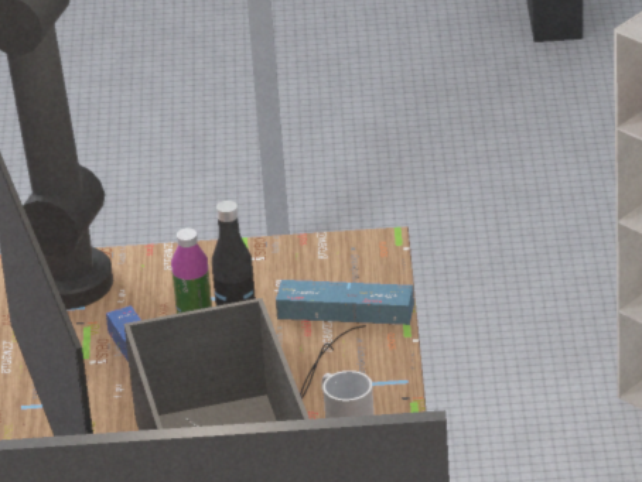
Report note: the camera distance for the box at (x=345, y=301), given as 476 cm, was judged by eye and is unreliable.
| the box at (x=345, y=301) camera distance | 466 cm. |
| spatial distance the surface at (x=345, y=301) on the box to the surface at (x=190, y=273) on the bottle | 24 cm. |
